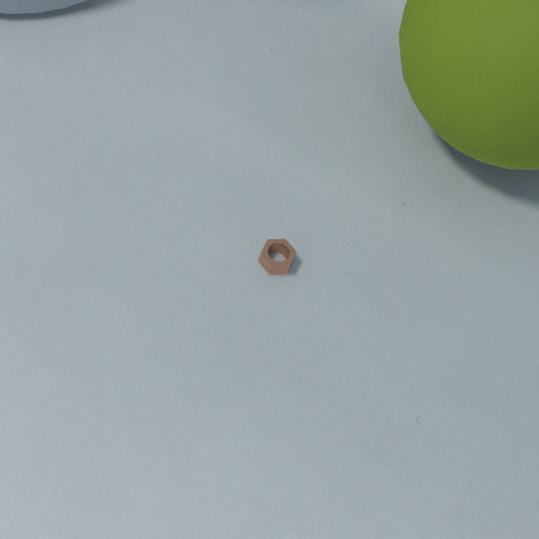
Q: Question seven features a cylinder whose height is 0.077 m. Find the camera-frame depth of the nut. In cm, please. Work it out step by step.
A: Actual size ≈ 1.0 cm
Edge pixels: (262, 249), (292, 264)
Size in the image = √((292 − 262)² + (264 − 249)²) = 34 px
Focal length ≈ 3260 px
Depth = focal length × actual size ÷ size in the image = 3260 × 1.0 ÷ 34 = 95.9 cm
